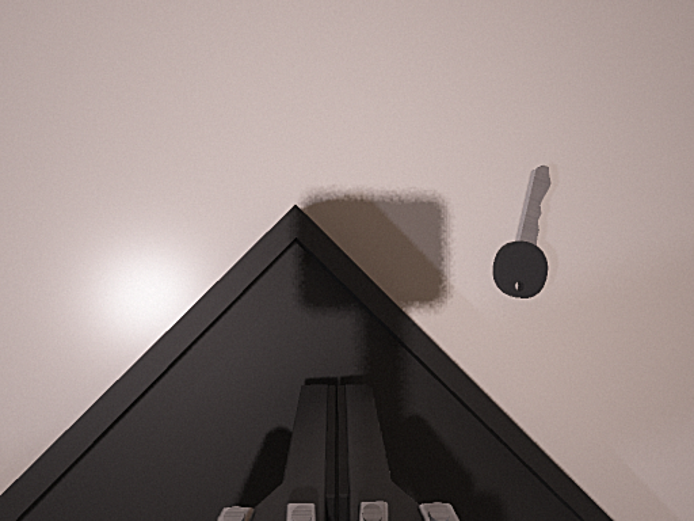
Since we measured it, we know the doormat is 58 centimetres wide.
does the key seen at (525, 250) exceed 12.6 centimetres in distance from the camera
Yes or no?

yes

